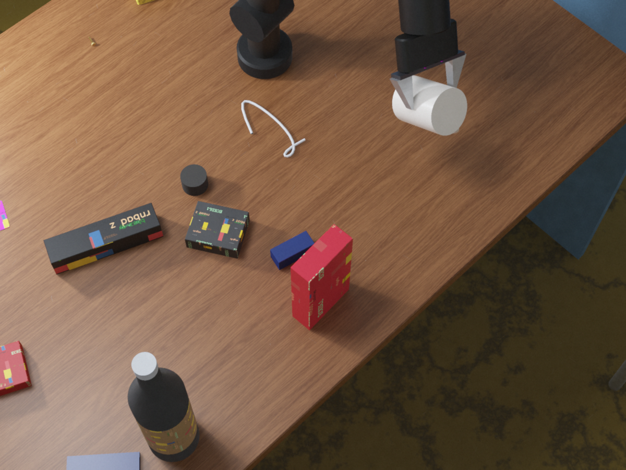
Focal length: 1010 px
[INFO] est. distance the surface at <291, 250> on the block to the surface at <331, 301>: 11cm
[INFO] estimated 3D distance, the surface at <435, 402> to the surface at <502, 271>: 36cm
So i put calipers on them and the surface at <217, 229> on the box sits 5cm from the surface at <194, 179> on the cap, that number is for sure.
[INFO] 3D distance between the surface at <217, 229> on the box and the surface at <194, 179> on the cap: 5cm
